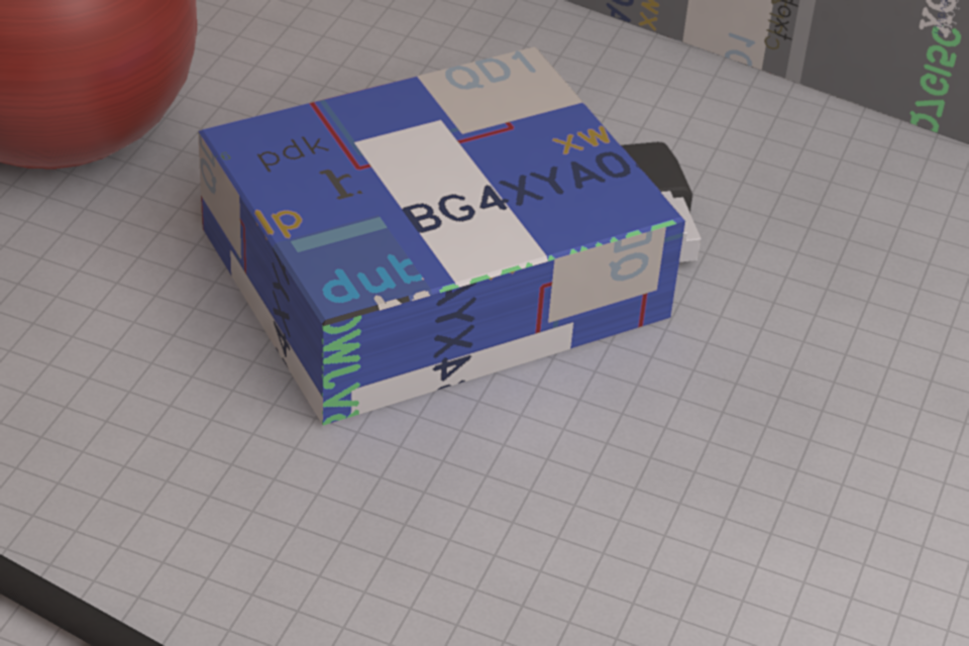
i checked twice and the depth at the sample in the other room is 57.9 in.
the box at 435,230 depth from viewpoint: 17.4 in
